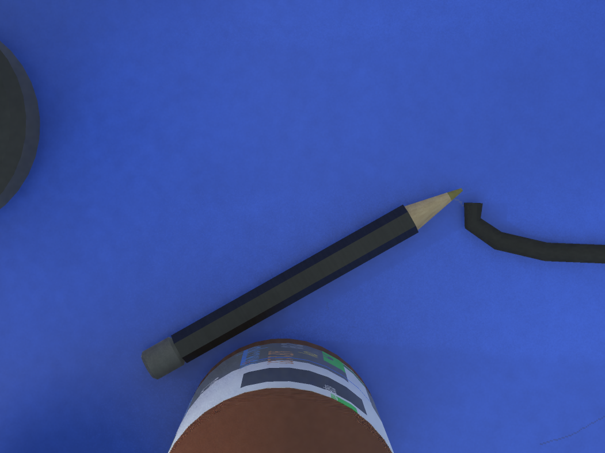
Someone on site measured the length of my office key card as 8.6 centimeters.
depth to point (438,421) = 51.2 centimeters
